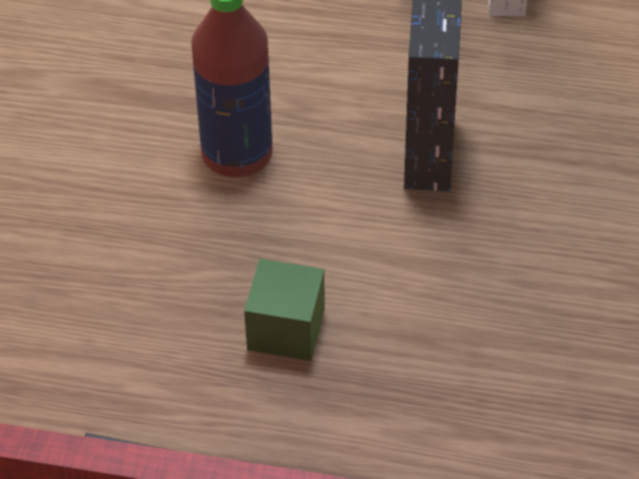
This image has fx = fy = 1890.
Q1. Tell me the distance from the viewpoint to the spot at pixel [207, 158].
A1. About 179 centimetres

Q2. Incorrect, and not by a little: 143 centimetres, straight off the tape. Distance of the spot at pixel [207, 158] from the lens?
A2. 143 centimetres

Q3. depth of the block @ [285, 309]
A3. About 129 centimetres

